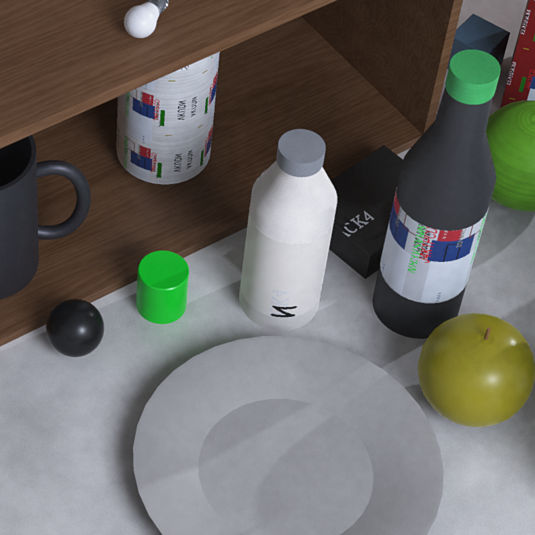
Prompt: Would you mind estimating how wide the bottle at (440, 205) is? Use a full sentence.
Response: In reality, the bottle at (440, 205) is 0.059 m wide.

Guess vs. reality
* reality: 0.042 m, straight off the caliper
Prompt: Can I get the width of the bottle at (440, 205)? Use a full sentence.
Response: In reality, the bottle at (440, 205) is 0.042 m wide.

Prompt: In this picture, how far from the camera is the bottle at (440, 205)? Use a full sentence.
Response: Relative to the camera, the bottle at (440, 205) sits at a depth of 0.773 m.

